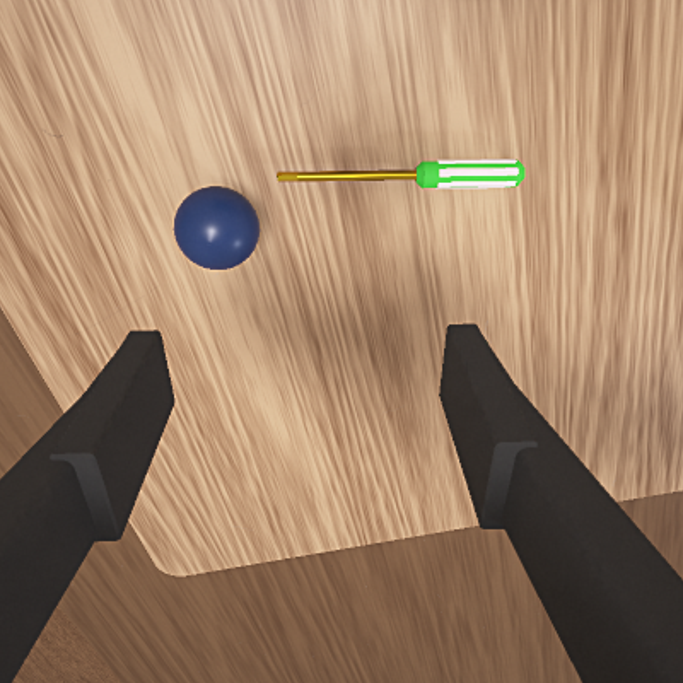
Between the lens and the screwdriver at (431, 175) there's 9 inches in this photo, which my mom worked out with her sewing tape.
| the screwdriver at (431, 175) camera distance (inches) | 9 |
